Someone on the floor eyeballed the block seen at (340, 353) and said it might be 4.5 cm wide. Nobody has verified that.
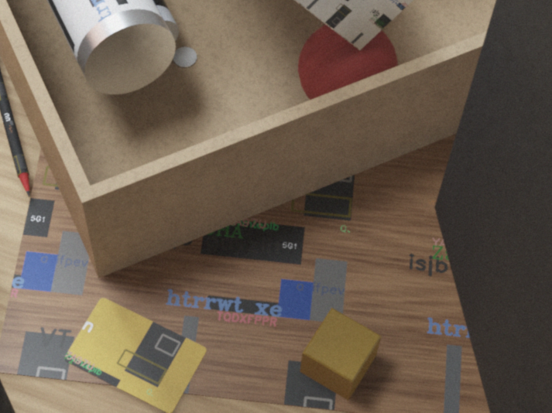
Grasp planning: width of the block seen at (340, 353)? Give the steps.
Depth ≈ 90.1 cm
Edges: (312, 337), (367, 369)
Span in the image = √((367 − 312)² + (369 − 337)²) = 64 px
Focal length ≈ 1340 px
Physical span = depth × span in the image / focal length = 90.1 × 64 / 1340 = 4.3 cm
